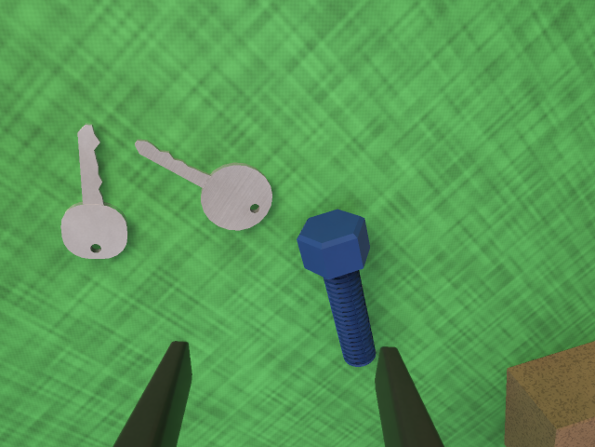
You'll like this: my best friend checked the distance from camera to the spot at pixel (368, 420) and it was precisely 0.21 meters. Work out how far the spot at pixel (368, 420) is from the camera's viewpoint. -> I'll go with the given 0.21 meters.
